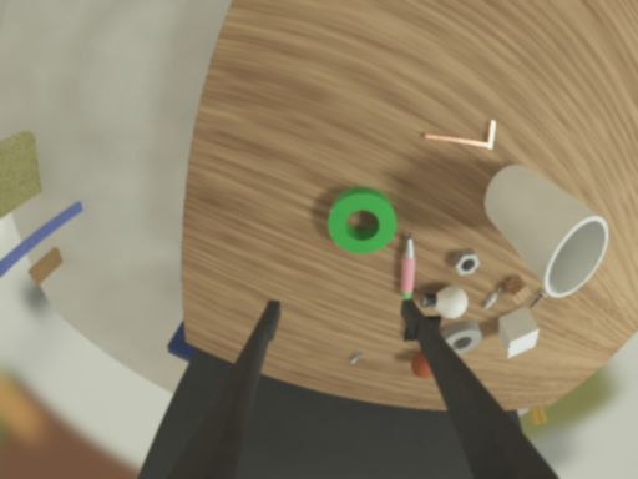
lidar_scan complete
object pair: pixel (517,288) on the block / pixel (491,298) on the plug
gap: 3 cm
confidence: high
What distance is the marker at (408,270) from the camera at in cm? Roughly 18.9 centimetres
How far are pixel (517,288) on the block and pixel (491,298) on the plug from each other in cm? 3 centimetres
